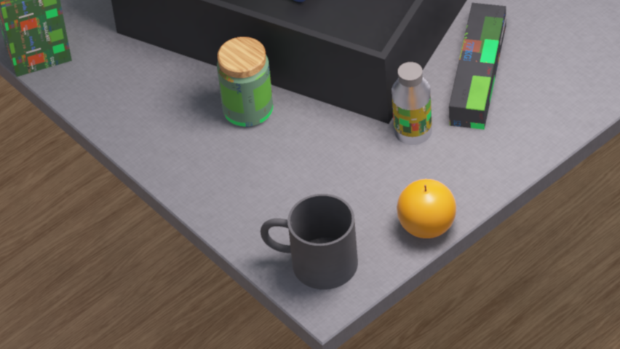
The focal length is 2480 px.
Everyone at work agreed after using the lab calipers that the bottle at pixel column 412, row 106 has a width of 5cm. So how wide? 5cm wide.
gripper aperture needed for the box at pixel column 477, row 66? 5cm wide.
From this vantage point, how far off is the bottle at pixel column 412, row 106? The depth is 327cm.
